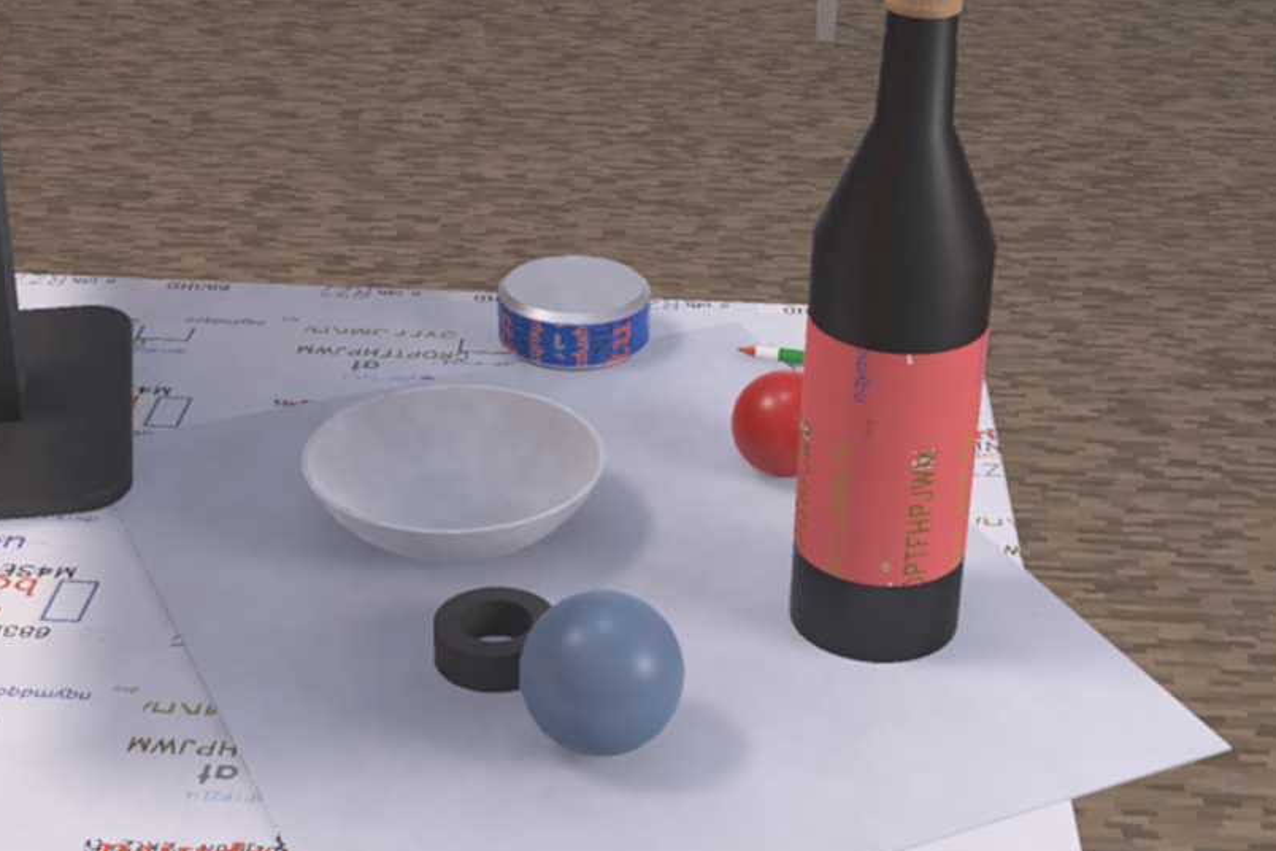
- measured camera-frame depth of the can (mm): 1173
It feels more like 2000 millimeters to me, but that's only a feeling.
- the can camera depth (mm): 1173
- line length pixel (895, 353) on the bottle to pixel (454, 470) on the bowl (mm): 284
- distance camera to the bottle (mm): 879
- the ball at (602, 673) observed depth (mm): 844
